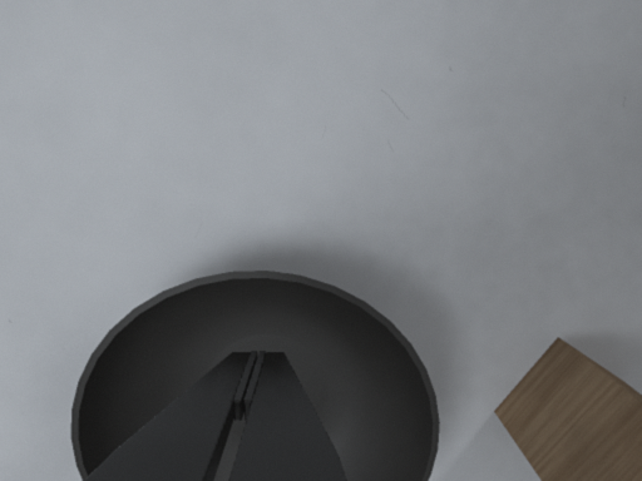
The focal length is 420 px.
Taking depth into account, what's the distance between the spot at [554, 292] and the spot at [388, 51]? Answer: ~5.8 inches
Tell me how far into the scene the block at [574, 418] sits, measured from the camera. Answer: ~7.5 inches
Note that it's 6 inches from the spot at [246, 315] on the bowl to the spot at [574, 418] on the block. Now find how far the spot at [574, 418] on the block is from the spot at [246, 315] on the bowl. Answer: 6 inches
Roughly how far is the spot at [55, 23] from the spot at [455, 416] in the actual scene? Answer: ~10.3 inches
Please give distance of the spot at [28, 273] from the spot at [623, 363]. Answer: ~11.8 inches
